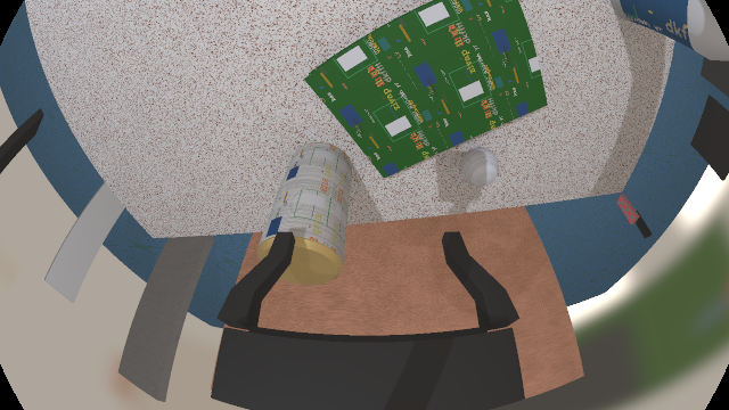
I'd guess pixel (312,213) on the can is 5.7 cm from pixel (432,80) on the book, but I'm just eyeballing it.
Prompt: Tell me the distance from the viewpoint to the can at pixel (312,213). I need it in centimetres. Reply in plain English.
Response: Relative to the camera, the can at pixel (312,213) sits at a depth of 17 cm.

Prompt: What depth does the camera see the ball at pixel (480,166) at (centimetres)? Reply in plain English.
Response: The ball at pixel (480,166) has a depth from the camera of 21.1 cm.

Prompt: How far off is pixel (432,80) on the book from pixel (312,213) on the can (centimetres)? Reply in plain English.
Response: The straight-line distance between pixel (312,213) on the can and pixel (432,80) on the book is 13.7 cm.

